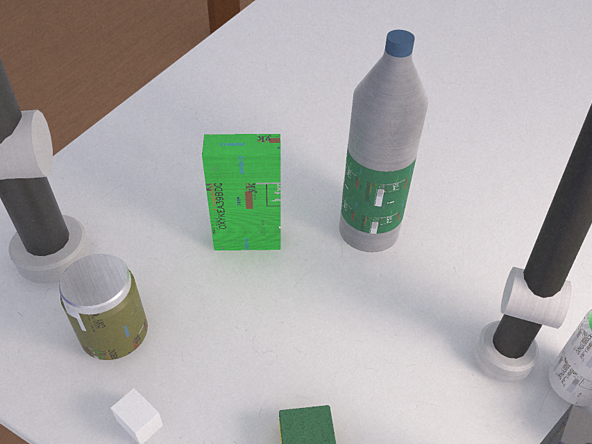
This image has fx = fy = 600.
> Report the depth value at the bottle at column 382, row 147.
69.8 centimetres
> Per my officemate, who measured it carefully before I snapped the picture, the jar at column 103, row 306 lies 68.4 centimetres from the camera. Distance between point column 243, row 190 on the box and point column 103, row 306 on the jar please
23.6 centimetres
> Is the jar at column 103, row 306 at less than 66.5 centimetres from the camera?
No
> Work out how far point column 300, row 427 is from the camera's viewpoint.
67.1 centimetres
